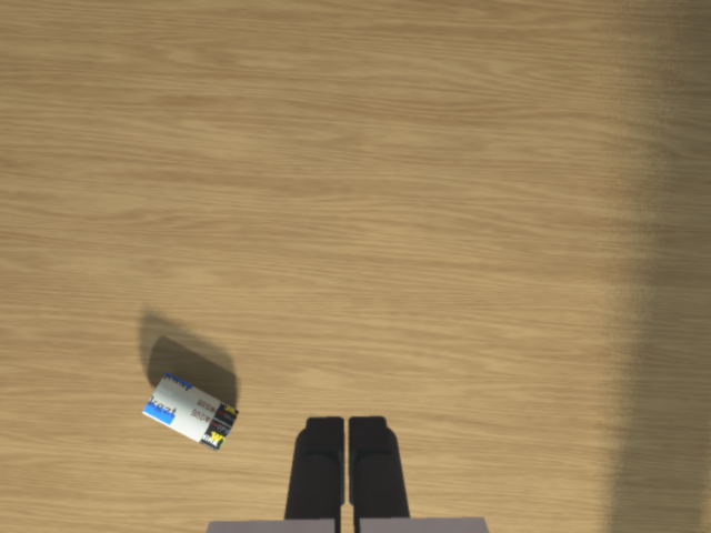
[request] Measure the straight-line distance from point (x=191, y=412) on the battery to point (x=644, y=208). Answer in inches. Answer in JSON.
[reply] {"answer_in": 14}
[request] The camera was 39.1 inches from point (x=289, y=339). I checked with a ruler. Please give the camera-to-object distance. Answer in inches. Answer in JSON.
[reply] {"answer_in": 39.1}
